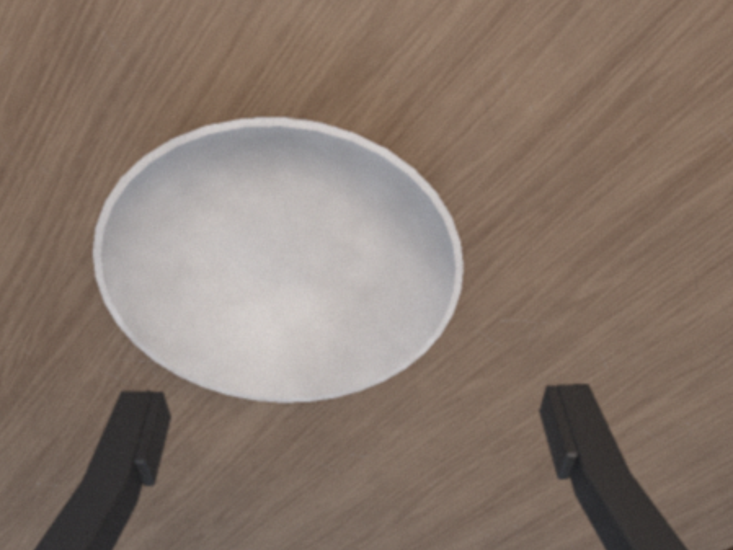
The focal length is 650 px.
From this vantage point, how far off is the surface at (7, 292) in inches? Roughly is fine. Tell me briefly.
The depth at the surface at (7, 292) is 13 in.
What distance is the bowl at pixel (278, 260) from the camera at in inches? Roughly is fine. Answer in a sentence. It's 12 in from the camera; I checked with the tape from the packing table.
The camera is separated from the bowl at pixel (278, 260) by 12 in.
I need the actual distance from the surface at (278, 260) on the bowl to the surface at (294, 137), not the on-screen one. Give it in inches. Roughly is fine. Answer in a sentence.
Taking depth into account, the surface at (278, 260) on the bowl and the surface at (294, 137) are 3 in apart.
